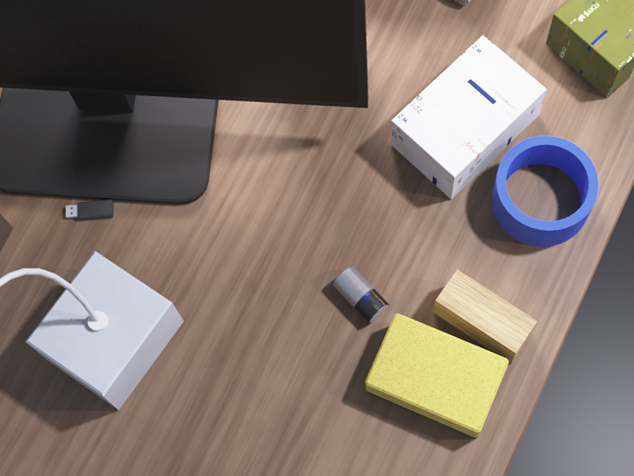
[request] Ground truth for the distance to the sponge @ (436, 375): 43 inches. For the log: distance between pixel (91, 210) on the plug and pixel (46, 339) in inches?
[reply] Straight line: 6 inches.
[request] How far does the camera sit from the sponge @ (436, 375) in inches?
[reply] That's given as 43 inches.
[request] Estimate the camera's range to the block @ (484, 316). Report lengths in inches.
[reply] The camera is 43 inches from the block @ (484, 316).
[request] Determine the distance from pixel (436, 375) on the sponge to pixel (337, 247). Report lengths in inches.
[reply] 7 inches
